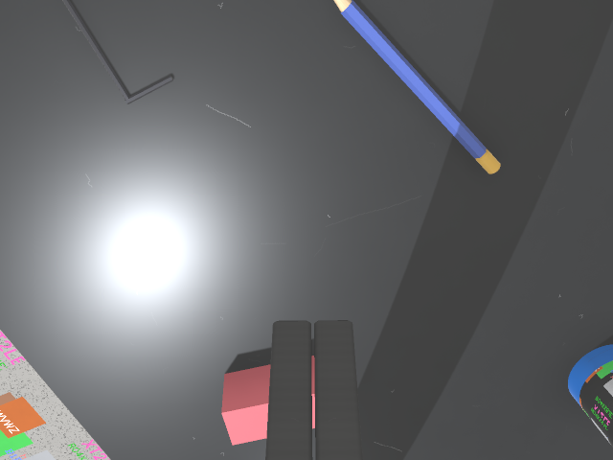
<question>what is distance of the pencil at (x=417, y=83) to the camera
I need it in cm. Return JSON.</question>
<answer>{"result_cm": 27.1}</answer>
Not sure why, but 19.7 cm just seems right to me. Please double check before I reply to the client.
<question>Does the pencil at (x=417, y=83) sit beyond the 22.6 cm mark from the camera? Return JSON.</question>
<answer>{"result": true}</answer>
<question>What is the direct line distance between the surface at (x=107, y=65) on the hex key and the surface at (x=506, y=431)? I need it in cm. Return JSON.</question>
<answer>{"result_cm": 37.7}</answer>
